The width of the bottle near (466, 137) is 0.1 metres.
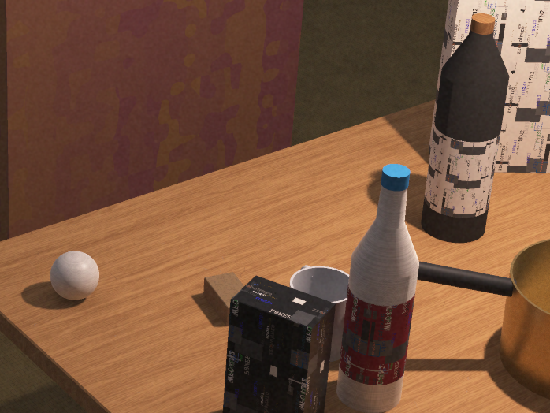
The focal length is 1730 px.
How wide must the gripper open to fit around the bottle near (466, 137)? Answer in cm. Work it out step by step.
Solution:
Actual size = 10.0 cm (from the question)
There's nothing to calculate: the width is 10.0 cm.
